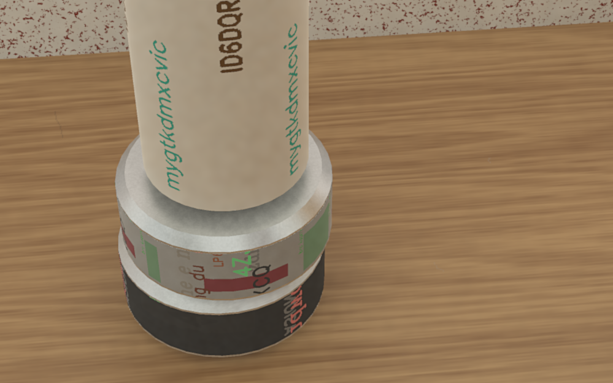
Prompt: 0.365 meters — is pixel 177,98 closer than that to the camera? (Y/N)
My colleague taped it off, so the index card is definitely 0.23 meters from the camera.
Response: N

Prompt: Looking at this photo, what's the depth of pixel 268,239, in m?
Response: About 0.469 meters

